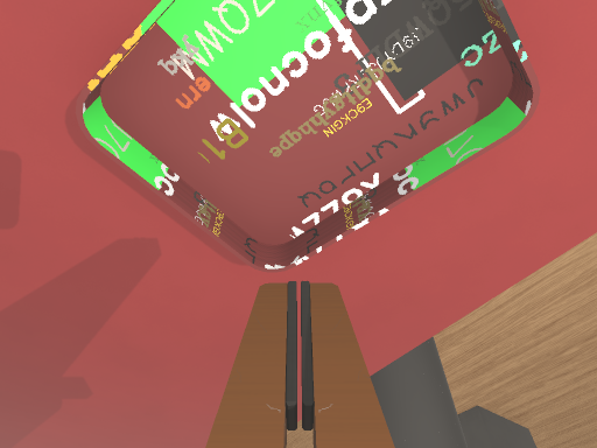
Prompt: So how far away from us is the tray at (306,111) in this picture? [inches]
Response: 6.5 inches

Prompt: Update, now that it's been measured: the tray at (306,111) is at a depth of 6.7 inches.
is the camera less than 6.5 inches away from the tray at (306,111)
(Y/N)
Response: N

